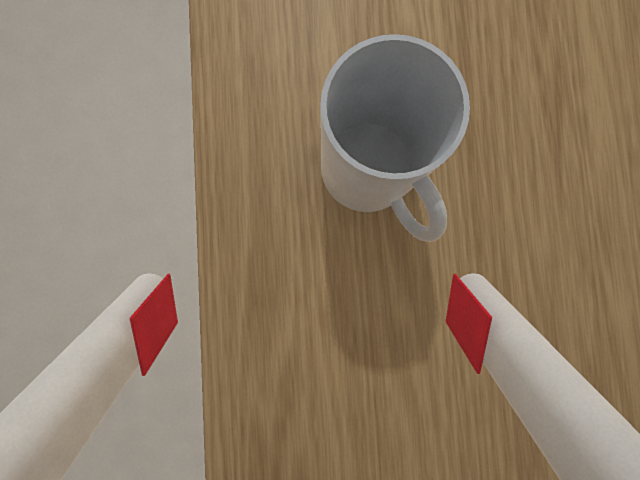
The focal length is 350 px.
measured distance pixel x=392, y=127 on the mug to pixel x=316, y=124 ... 6.3 cm.
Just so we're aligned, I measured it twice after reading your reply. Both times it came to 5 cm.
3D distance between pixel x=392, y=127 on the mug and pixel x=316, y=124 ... 5 cm.
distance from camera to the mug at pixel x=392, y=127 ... 22.5 cm.
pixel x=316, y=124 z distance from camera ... 23.4 cm.
